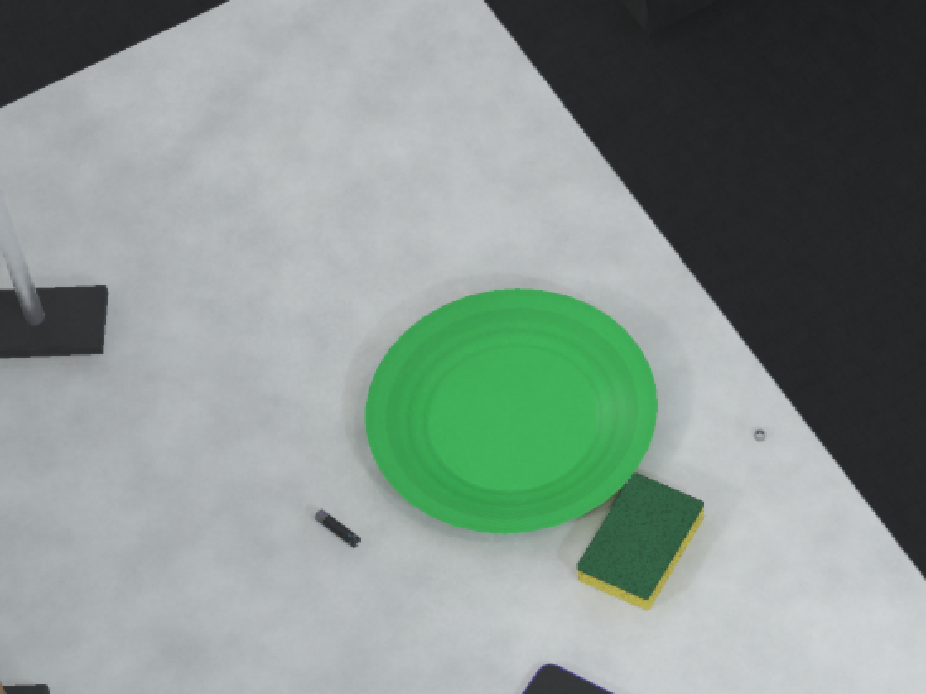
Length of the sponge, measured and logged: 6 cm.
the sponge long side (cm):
6
